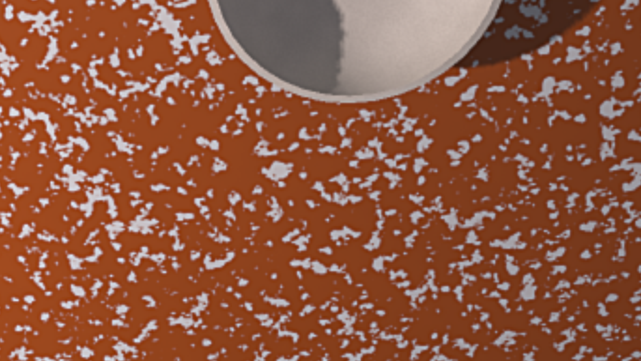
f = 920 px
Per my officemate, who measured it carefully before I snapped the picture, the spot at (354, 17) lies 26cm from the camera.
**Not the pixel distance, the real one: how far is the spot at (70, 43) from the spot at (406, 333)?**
15.8cm.

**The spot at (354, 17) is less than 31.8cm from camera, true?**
Yes.

